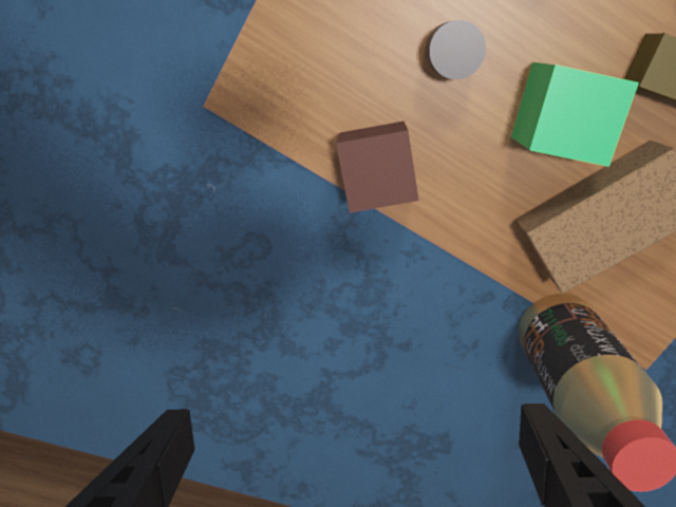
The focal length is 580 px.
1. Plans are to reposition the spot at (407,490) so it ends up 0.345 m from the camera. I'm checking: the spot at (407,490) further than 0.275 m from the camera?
Yes.
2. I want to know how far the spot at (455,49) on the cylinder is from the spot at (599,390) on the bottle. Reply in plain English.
roughly 0.187 m
